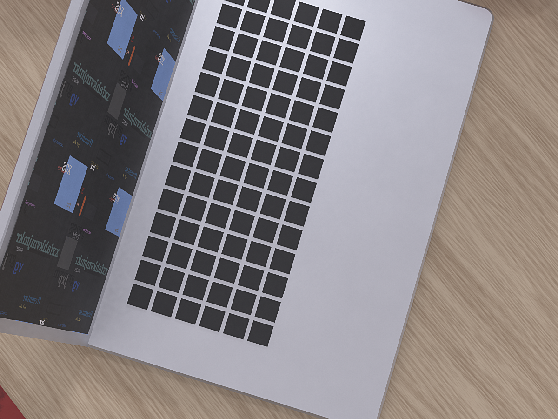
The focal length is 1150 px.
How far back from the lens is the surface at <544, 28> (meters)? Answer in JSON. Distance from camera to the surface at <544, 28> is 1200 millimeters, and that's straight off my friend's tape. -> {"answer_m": 1.2}
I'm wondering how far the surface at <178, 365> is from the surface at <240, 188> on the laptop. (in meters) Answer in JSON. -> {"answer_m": 0.187}
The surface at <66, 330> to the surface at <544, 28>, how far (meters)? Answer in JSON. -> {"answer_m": 0.579}
